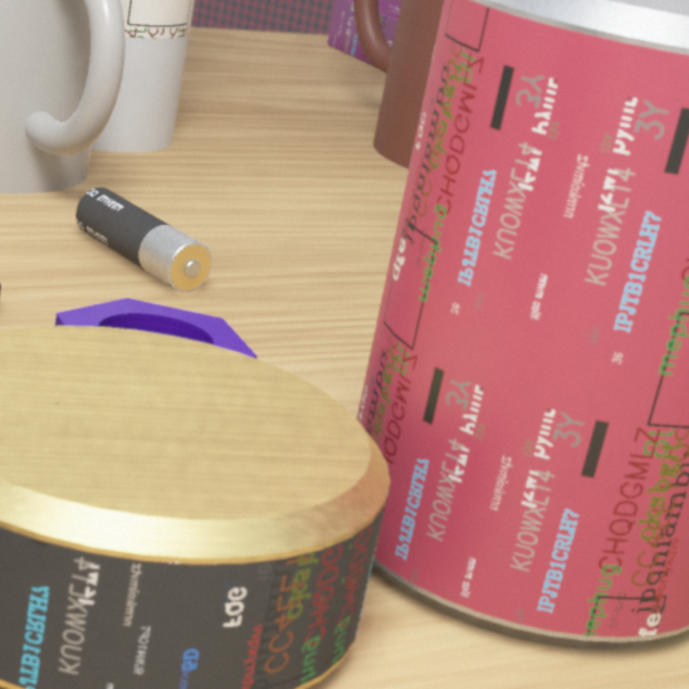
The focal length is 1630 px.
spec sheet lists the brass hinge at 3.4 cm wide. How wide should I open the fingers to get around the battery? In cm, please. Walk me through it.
Distance ≈ 44.6 cm
Endpoints: (130, 261), (156, 218)
Size in the image = √((156 - 130)² + (261 - 218)²) = 50 px
True size = distance × size in the image / focal length = 44.6 × 50 / 1630 = 1.4 cm
